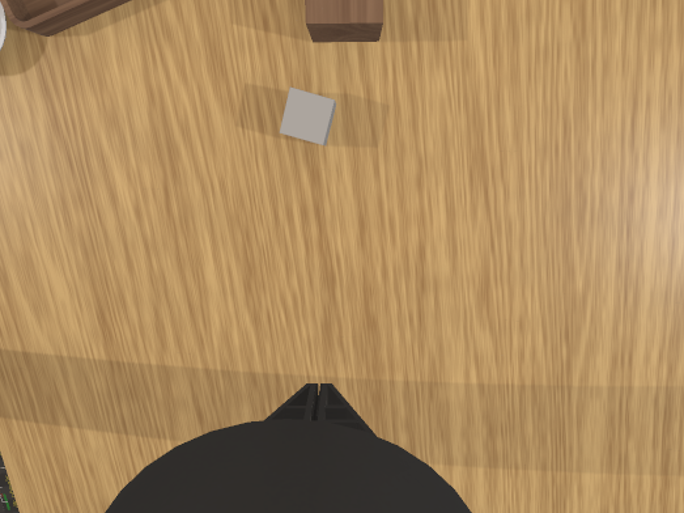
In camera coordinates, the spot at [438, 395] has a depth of 42.3 cm.
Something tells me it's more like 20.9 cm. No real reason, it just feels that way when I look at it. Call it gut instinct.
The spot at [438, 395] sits 42.3 cm from the camera.
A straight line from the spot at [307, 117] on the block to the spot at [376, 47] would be 8.4 cm long.
